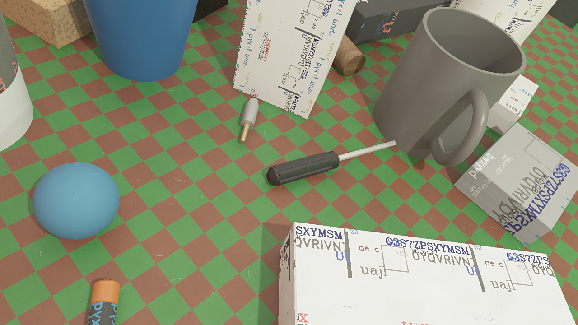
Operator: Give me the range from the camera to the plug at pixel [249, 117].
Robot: About 31.4 cm.
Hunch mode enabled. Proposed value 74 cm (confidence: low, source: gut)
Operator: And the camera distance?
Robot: About 31.4 cm.
